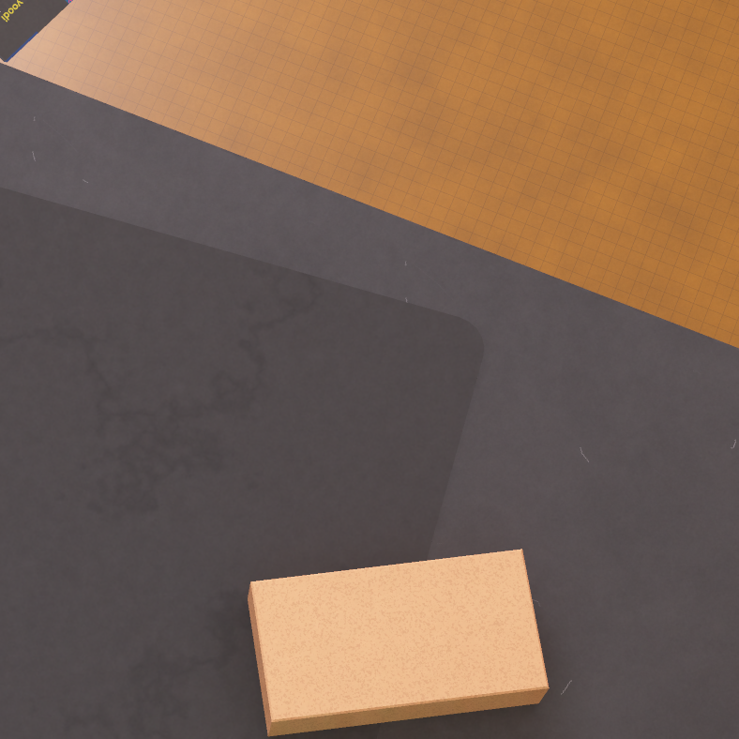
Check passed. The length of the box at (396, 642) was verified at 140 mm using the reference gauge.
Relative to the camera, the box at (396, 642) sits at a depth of 1253 mm.
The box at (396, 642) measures 76 mm across.
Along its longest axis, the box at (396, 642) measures 140 mm.
